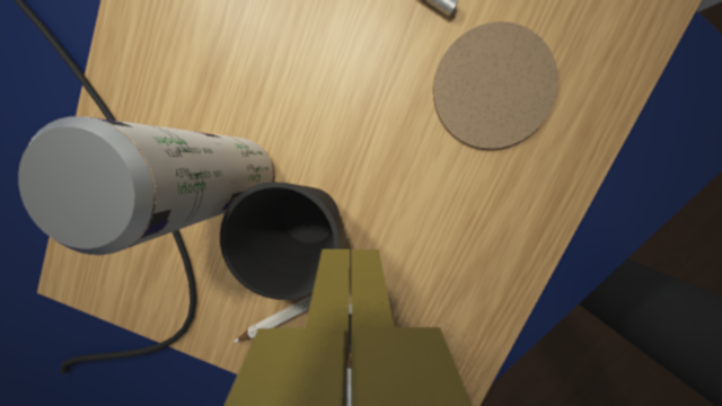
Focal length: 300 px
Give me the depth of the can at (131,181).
around 10.7 centimeters

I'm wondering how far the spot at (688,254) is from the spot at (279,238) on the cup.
around 142.4 centimeters

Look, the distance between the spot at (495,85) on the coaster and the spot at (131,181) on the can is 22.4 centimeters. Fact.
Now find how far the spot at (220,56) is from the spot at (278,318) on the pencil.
around 21.4 centimeters

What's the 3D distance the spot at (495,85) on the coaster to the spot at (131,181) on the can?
22.4 centimeters

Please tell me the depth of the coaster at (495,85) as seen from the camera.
around 21.4 centimeters

